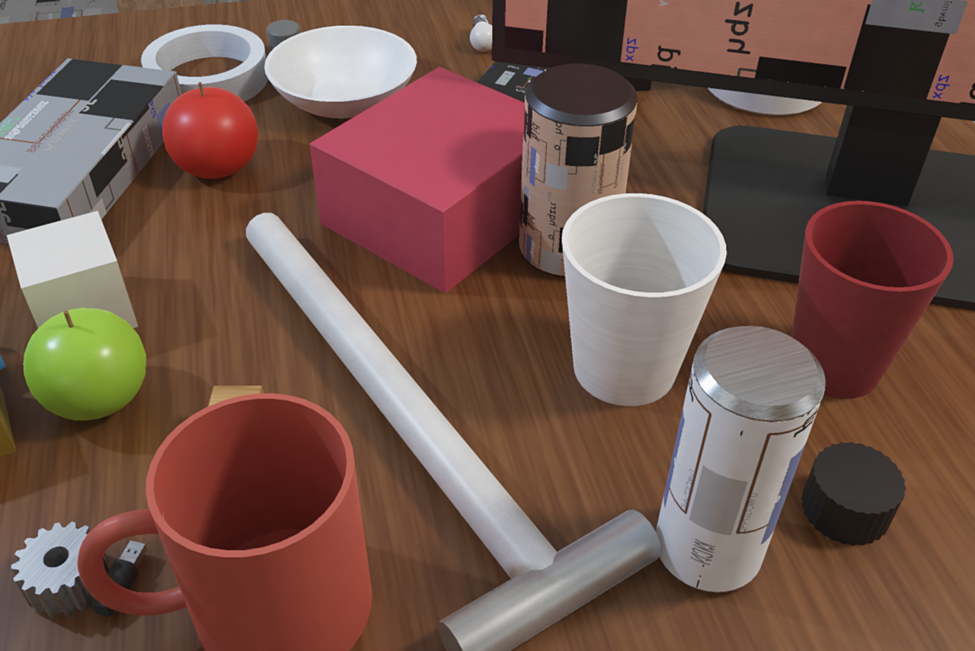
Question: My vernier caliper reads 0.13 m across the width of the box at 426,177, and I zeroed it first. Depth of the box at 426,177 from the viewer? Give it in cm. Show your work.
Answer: True size ≈ 13.0 cm (your figure)
Edges: (347, 121), (519, 217)
Size in pixels = √((519 - 347)² + (217 - 121)²) = 197 px
Focal length ≈ 990 px
Depth = focal length × true size / size in pixels = 990 × 13.0 / 197 = 65.3 cm
